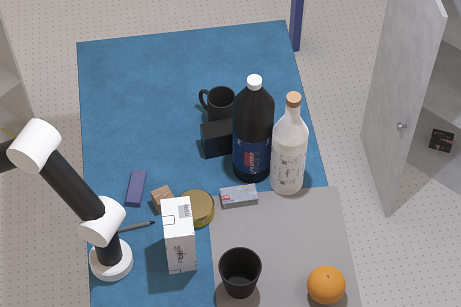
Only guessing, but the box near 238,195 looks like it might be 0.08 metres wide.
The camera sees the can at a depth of 1.81 metres.
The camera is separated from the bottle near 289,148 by 1.72 metres.
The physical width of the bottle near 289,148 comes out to 0.07 metres.
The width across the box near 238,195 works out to 0.05 metres.
